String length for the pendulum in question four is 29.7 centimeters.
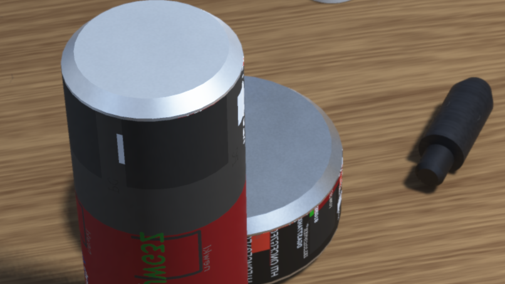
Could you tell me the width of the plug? 1.8 centimeters
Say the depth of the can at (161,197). 50.8 centimeters
